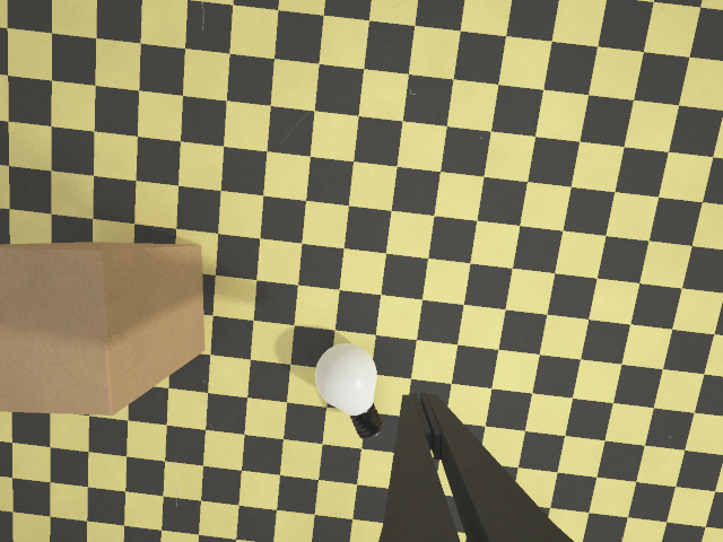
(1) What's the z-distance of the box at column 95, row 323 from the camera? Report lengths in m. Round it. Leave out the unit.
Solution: 0.13
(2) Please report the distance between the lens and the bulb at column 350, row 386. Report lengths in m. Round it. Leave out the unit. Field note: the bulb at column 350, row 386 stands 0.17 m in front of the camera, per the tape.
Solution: 0.17
